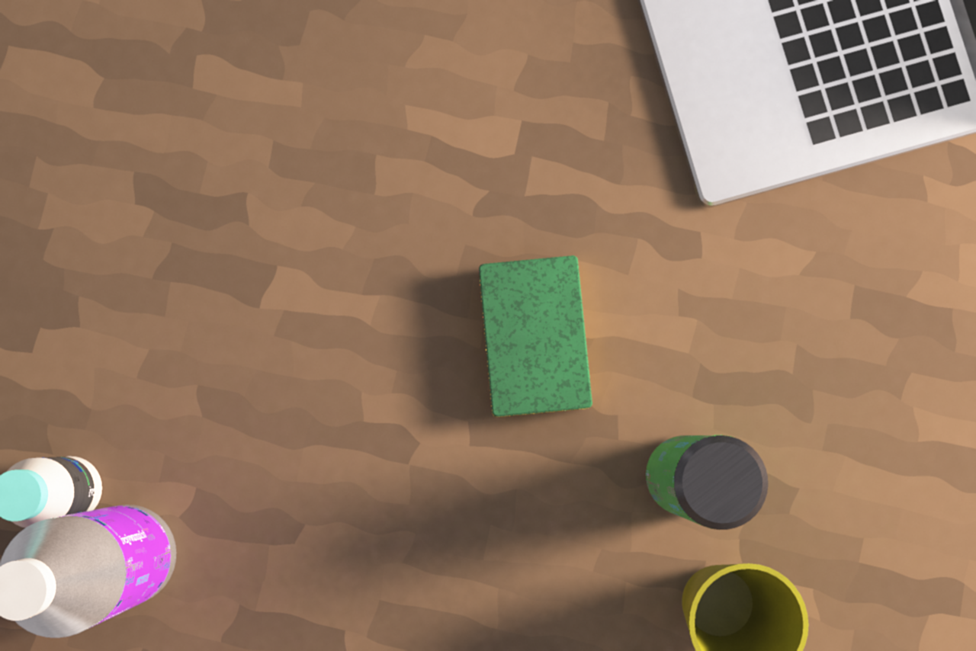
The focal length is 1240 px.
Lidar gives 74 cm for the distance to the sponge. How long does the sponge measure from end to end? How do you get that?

Distance = 74.0 cm, as given
Edge pixels: (528, 260), (542, 412)
Span in the image = sqrt((542 - 528)**2 + (412 - 260)**2) = 153 px
Actual span = distance * span in the image / focal length = 74.0 * 153 / 1240 = 9.1 cm
